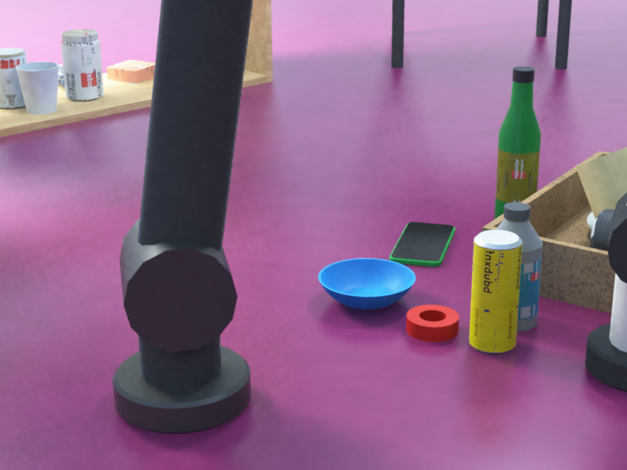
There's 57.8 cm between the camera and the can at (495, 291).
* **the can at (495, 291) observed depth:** 57.8 cm
